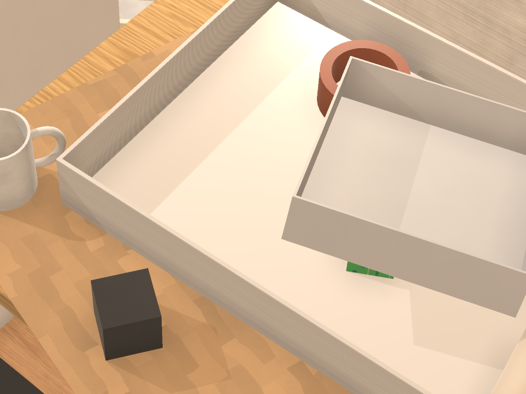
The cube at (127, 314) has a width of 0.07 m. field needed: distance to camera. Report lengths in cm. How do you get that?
Actual span ≈ 7.0 cm (given)
Edge pixels: (96, 321), (158, 306)
Span in the image = √((158 - 96)² + (321 - 306)²) = 64 px
Focal length ≈ 1320 px
Distance from the camera = focal length · actual span / span in the image = 1320 · 7.0 / 64 = 144.4 cm
